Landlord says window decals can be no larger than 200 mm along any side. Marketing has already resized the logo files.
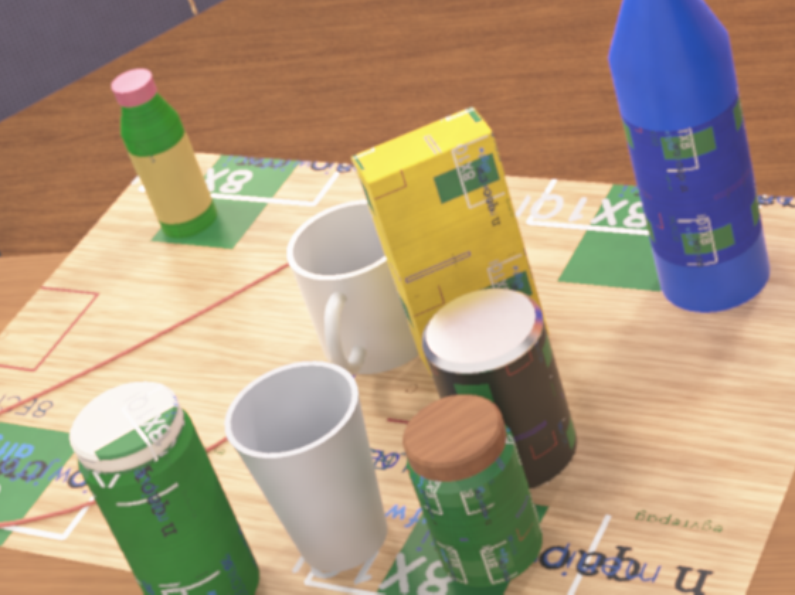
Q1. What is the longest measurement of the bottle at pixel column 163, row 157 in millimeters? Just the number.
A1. 139

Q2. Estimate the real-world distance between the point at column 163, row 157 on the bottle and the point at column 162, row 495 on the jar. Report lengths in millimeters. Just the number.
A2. 419

